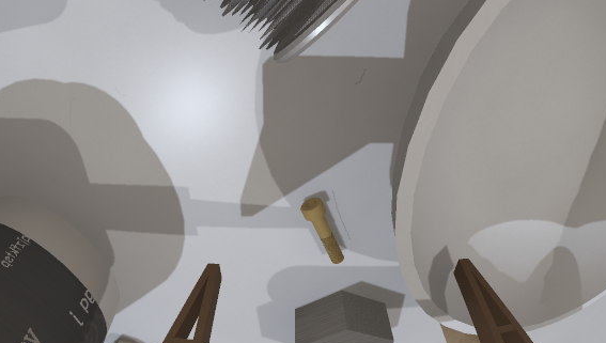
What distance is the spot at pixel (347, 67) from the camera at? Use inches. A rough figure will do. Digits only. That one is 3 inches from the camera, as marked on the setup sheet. 3
